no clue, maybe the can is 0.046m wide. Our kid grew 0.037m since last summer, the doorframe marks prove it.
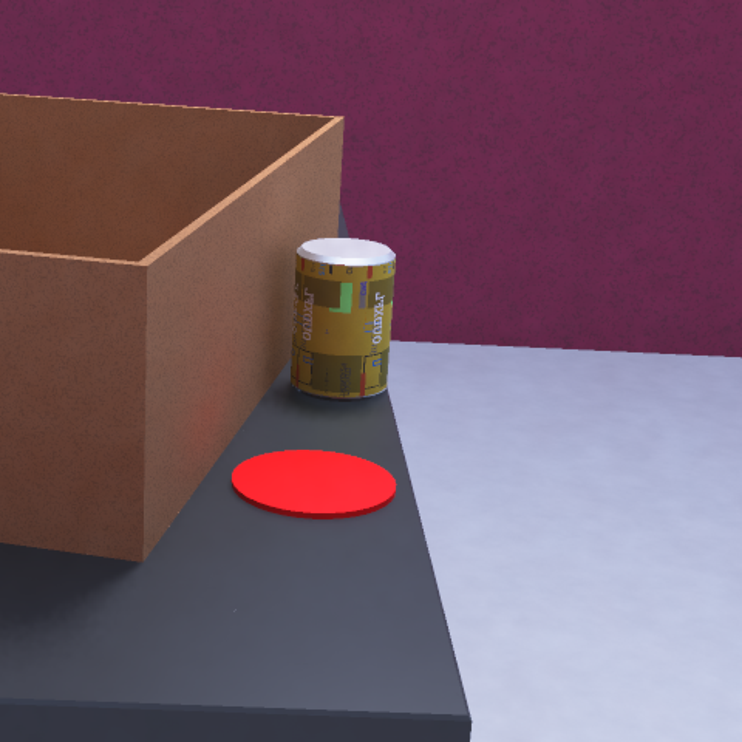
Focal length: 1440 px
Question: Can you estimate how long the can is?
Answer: 0.122m

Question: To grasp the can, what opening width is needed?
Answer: 0.071m

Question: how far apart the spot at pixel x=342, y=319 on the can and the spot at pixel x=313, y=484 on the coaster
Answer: 0.182m

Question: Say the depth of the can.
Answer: 1.051m

